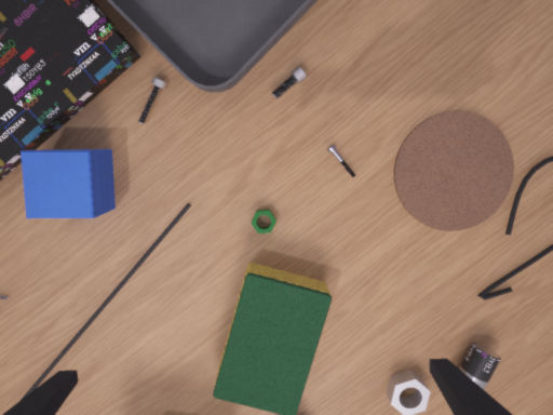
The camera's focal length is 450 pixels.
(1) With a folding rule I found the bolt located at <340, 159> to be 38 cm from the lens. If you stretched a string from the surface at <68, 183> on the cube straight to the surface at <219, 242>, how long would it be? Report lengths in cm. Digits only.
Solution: 13
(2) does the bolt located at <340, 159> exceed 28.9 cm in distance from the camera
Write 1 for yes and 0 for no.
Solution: 1
